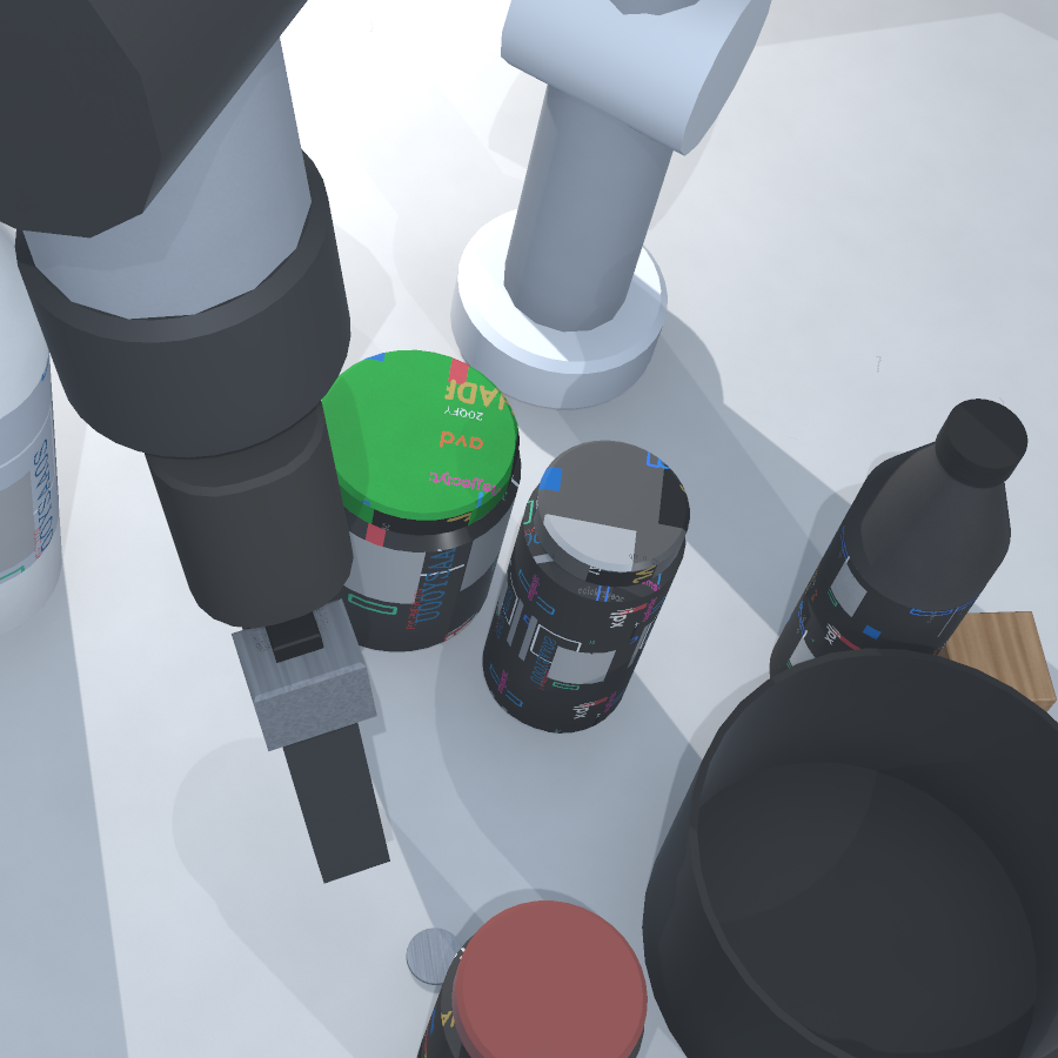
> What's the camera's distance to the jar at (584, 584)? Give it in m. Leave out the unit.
0.758
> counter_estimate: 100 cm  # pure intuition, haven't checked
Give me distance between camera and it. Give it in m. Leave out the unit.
0.758
